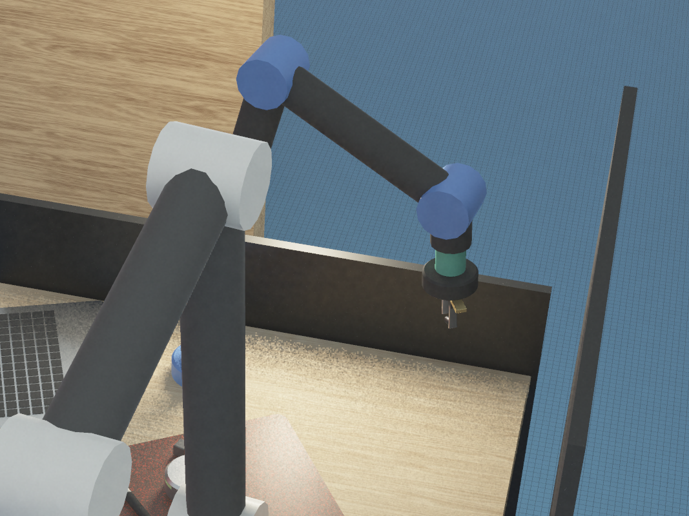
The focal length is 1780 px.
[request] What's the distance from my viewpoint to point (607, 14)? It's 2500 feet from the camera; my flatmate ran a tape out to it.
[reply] Roughly 19.1 feet. The 2500 feet figure must have the wrong number or unit.
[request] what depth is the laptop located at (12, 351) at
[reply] around 9.3 feet
